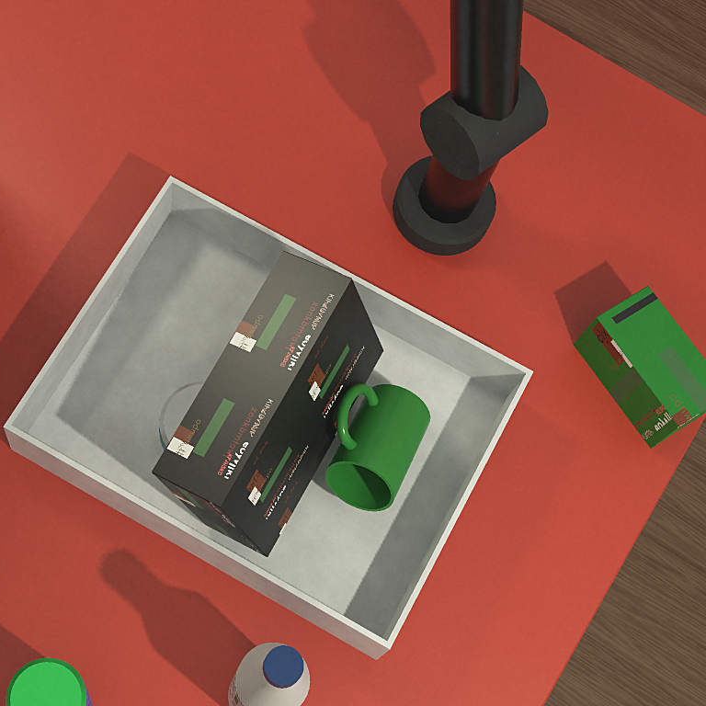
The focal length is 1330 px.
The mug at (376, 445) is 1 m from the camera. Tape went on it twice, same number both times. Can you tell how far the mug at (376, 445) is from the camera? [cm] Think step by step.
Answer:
Distance from the camera ≈ 100.0 cm (given)
No estimate is needed, so the answer is 100.0 cm.
